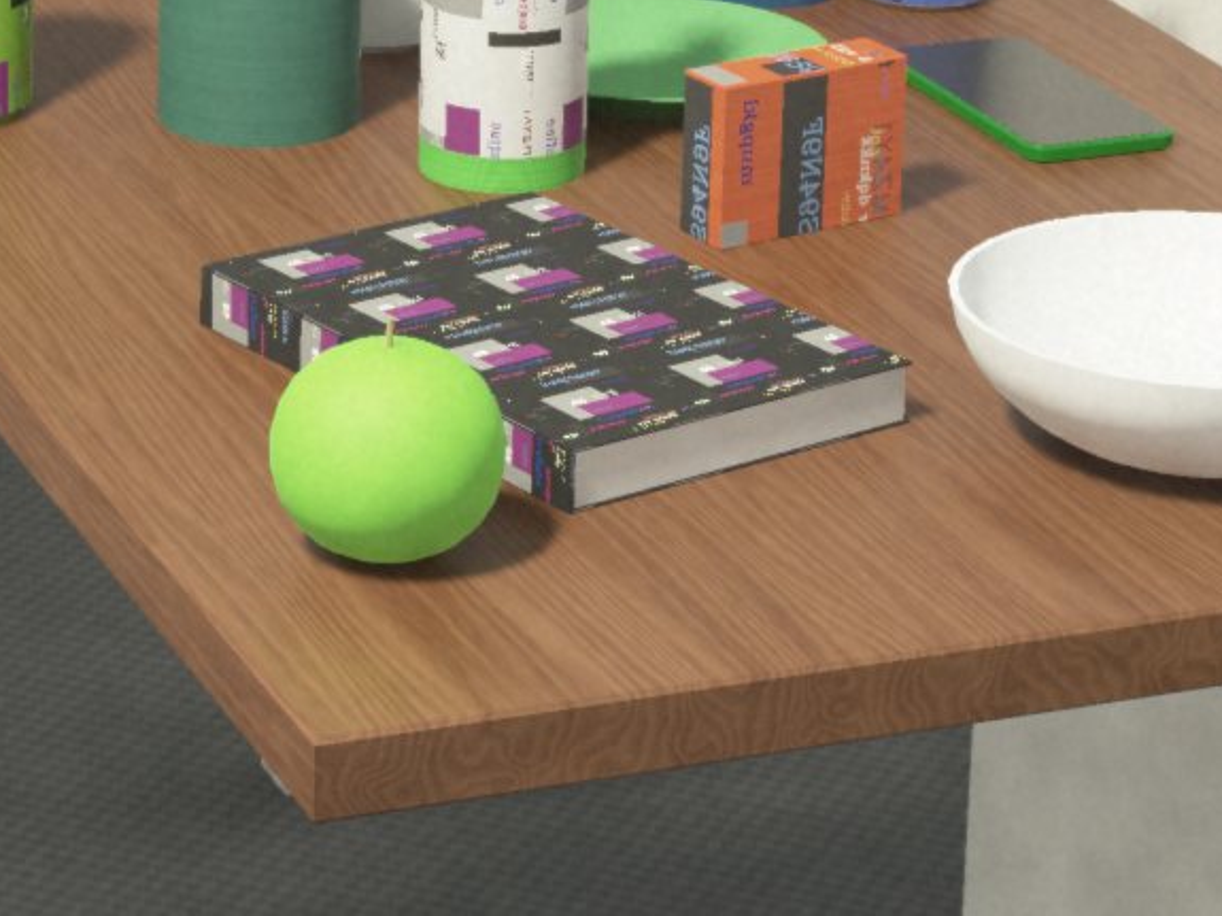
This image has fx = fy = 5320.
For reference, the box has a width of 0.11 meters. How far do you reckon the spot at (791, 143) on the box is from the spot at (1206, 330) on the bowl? About 0.24 meters
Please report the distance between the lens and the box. About 2.47 meters
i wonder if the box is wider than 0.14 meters No
